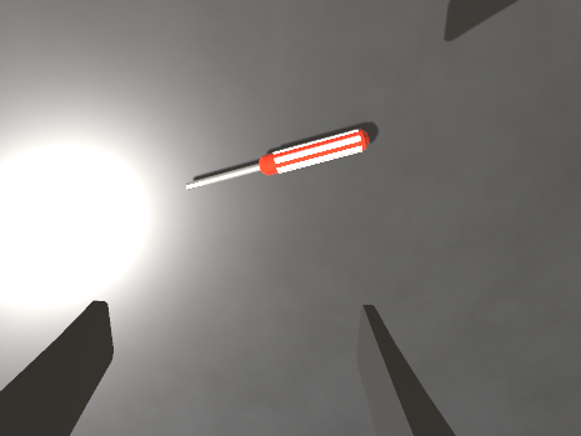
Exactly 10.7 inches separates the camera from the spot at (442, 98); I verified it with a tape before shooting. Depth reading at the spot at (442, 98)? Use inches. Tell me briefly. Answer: According to the information above, 10.7 inches.
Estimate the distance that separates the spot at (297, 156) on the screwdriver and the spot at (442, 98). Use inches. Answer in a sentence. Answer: I get 3.5 inches.
